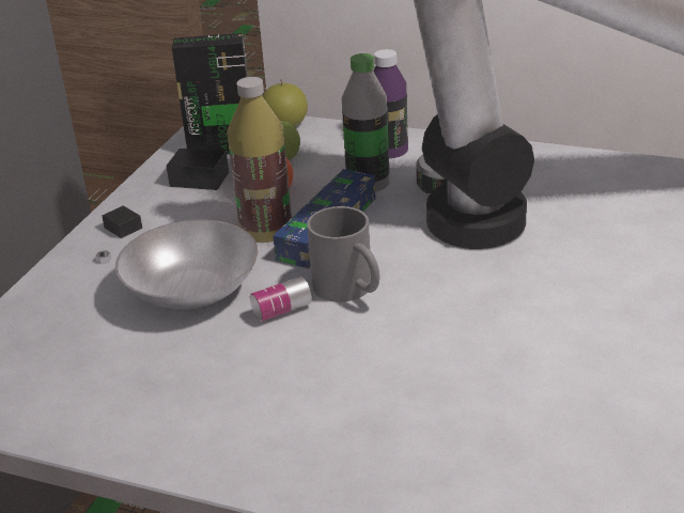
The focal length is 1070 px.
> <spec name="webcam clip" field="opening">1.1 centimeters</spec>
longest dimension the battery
6.6 centimeters
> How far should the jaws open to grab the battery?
3.2 centimeters
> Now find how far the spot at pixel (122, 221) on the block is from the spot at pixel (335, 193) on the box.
26.9 centimeters
